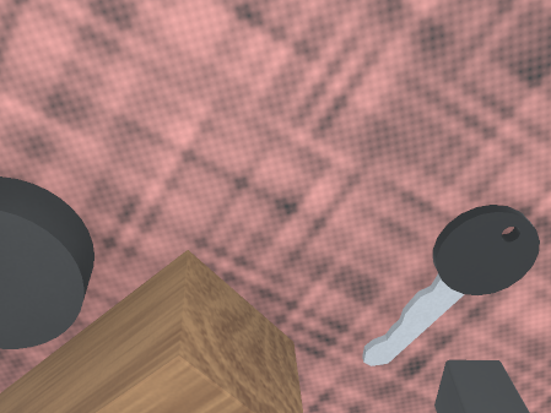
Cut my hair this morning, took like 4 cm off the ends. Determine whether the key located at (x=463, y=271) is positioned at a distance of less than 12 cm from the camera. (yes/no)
No.
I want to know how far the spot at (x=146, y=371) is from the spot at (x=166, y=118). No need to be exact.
5 cm.
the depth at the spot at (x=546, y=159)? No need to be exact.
13 cm.
